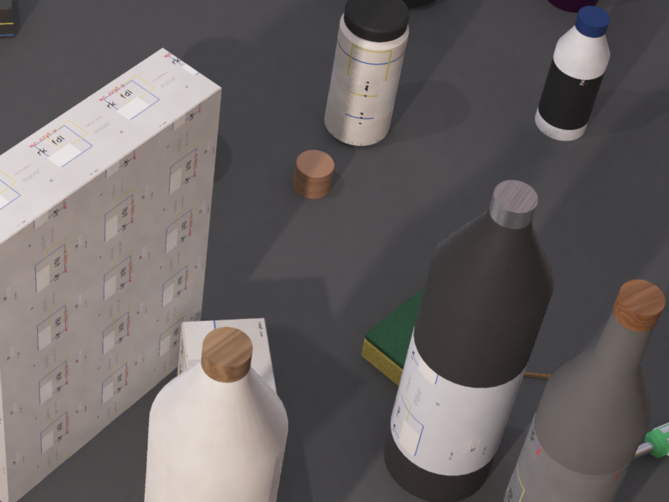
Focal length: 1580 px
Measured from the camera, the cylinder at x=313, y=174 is 1.43m away.
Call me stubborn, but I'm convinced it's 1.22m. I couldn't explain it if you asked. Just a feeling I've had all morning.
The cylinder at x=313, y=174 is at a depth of 1.43m.
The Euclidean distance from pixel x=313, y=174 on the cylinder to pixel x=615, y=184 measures 0.3m.
